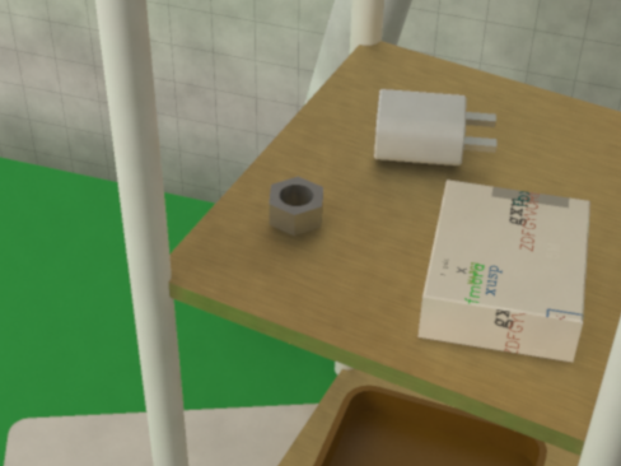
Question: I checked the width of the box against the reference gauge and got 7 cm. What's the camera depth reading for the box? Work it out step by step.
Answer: Actual size ≈ 7.0 cm (your figure)
Edges: (431, 259), (584, 282)
Size in the image = sqrt((584 - 431)^2 + (282 - 259)^2) = 155 px
Focal length ≈ 1170 px
Depth = focal length * actual size / size in the image = 1170 * 7.0 / 155 = 52.8 cm
